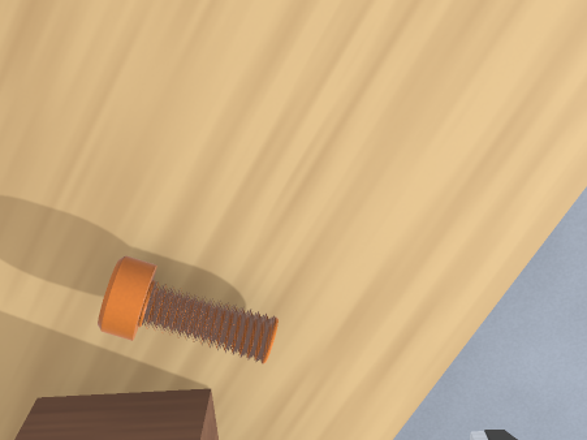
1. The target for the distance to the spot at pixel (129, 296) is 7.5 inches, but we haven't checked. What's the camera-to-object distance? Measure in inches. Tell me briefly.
I'd say 7.2 inches.
